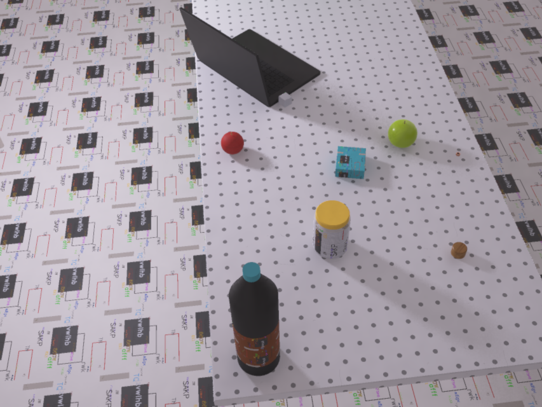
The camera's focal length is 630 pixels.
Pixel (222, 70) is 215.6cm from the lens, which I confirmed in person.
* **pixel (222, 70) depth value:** 215.6cm
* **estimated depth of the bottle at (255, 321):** 127.5cm
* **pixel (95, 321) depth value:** 255.9cm
